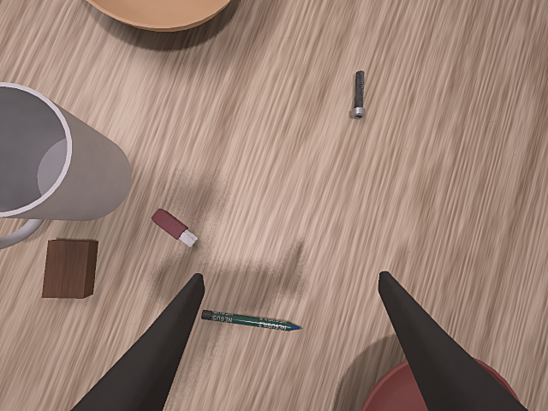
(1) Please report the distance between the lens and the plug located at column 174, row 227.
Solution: approximately 28.9 cm
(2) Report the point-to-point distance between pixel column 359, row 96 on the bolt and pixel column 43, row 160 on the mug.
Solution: approximately 33.8 cm
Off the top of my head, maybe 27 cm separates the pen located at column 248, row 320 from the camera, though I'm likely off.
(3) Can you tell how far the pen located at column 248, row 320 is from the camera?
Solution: approximately 29.4 cm
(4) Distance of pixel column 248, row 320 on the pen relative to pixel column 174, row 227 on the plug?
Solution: approximately 12.1 cm
